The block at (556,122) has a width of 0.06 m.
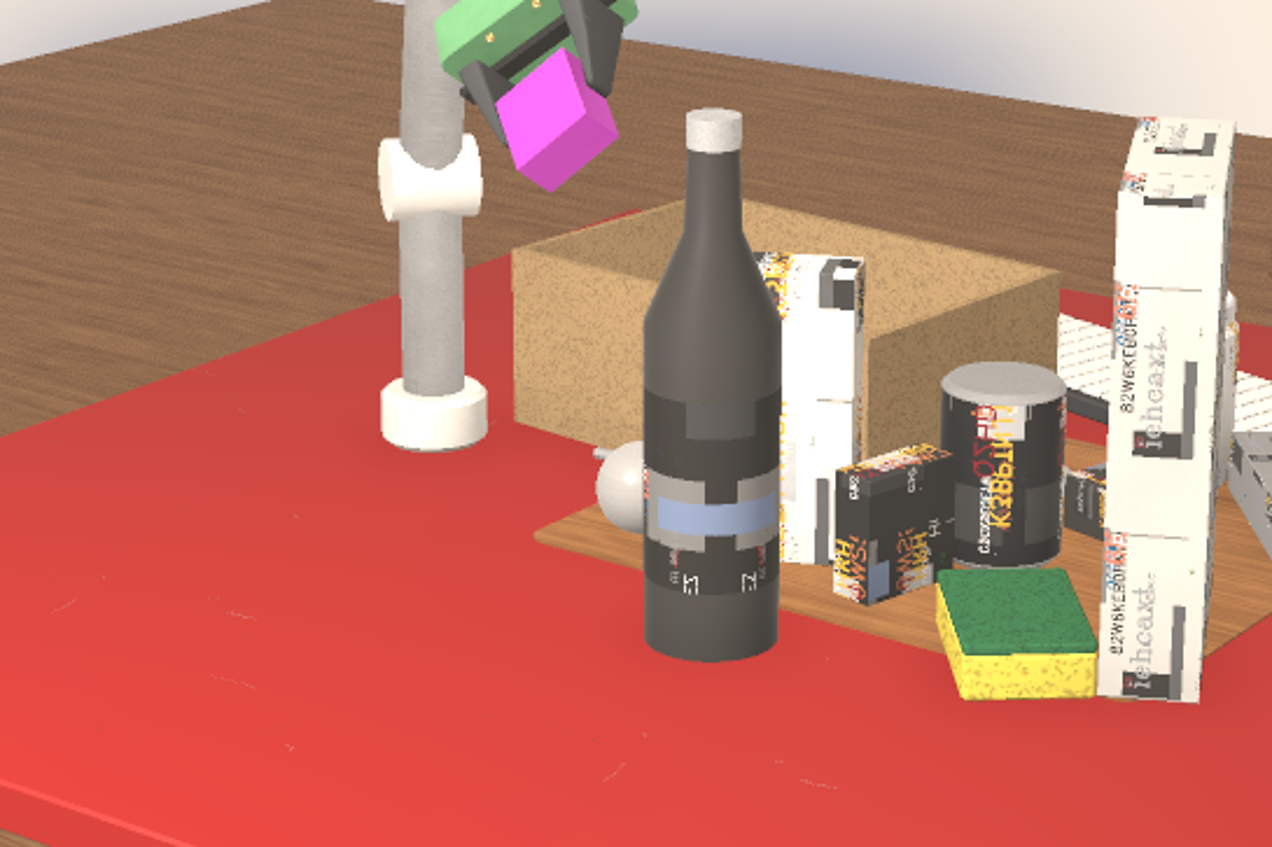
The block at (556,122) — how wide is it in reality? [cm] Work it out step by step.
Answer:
True size = 6.0 cm, as given
There's nothing to calculate: the width is 6.0 cm.
